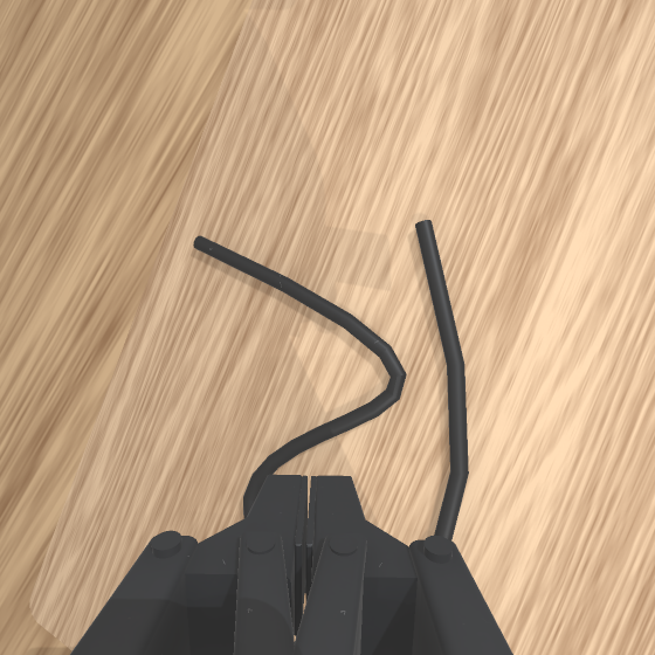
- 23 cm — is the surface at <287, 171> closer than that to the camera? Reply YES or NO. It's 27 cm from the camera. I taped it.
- NO
